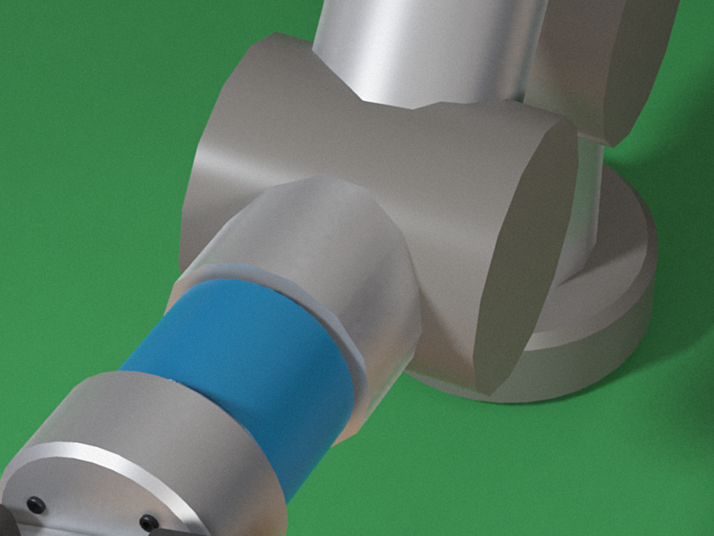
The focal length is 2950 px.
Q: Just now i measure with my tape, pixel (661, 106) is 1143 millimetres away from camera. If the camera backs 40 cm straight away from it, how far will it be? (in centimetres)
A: That would be 154.3 cm.
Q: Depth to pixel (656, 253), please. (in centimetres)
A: 104.5 cm.
